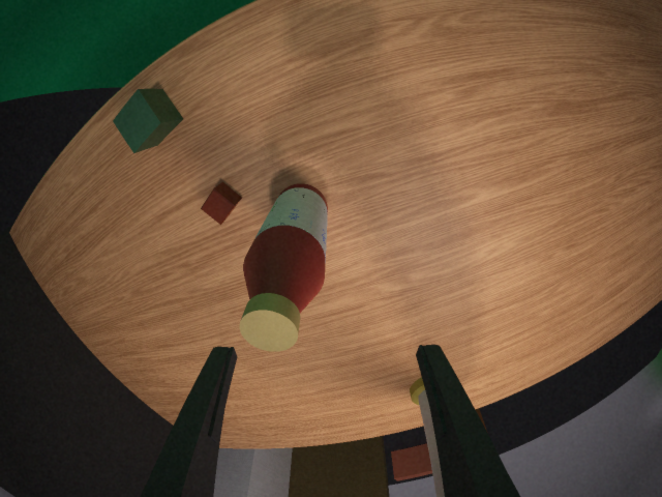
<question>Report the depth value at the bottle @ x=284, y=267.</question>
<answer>~15.2 cm</answer>
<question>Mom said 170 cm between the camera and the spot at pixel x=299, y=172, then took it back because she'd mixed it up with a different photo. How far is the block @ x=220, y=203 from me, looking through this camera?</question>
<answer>~25.1 cm</answer>
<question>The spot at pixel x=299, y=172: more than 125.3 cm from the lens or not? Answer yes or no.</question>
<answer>no</answer>
